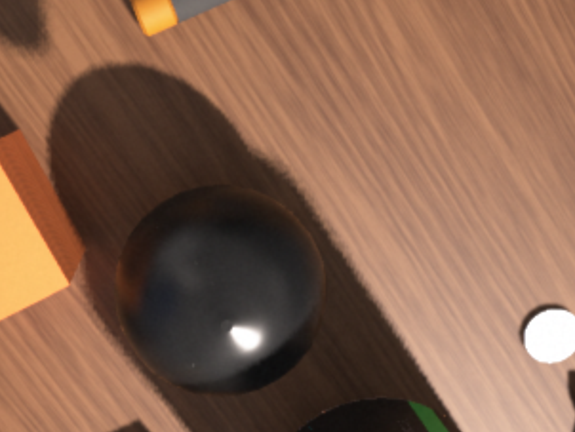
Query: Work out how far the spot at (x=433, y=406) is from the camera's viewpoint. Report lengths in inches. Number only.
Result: 10
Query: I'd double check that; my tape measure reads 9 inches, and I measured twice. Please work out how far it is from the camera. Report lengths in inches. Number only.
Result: 9
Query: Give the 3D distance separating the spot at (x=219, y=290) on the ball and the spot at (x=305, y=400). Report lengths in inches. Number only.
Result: 3
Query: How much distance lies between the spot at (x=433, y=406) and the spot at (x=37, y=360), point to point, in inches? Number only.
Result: 5
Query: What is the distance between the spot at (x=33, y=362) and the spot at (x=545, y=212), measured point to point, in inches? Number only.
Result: 6
